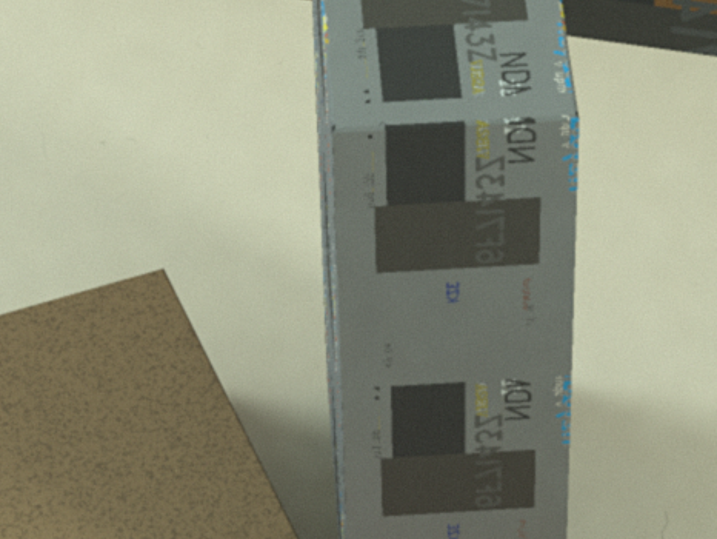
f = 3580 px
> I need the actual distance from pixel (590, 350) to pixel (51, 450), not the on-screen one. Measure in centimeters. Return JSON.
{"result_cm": 18.3}
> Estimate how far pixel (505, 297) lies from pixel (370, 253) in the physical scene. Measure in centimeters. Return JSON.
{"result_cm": 3.7}
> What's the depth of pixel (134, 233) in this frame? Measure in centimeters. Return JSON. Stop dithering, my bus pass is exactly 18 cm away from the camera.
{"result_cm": 113.6}
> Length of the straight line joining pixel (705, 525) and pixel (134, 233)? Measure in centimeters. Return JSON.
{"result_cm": 21.4}
